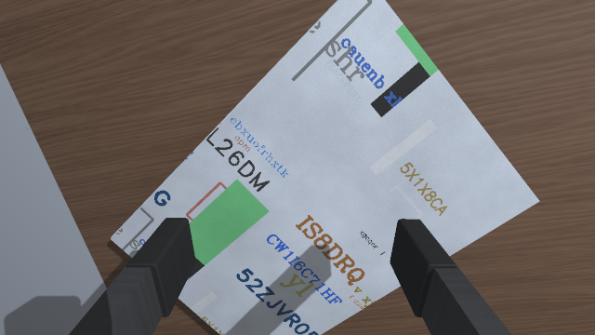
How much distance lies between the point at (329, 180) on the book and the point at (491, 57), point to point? My estimate is 11.3 centimeters.
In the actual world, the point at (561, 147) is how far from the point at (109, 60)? Roughly 28.5 centimeters in a straight line.
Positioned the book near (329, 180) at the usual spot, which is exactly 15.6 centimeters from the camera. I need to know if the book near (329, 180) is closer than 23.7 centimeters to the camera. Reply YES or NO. YES.
